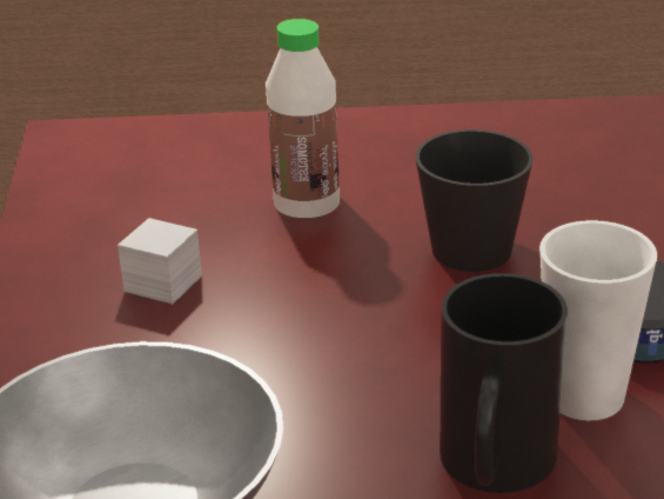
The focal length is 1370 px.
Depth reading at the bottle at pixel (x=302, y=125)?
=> 1027 mm
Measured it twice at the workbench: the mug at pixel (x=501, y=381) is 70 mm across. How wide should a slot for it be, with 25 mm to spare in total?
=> 95 mm
